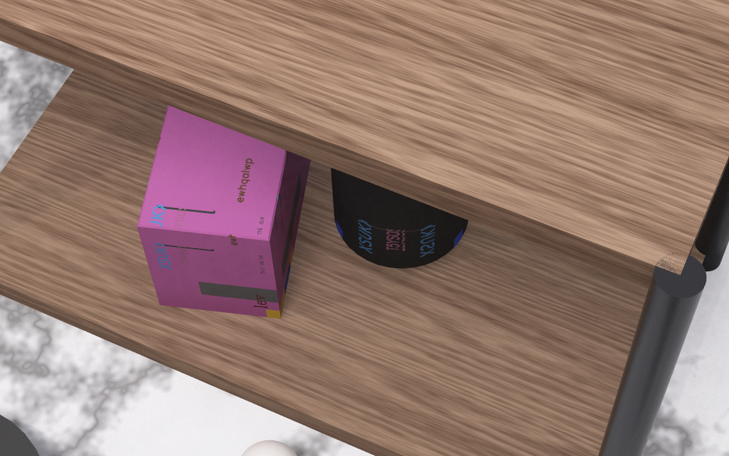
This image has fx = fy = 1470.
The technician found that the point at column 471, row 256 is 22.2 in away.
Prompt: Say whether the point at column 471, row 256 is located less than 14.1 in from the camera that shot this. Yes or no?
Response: No.

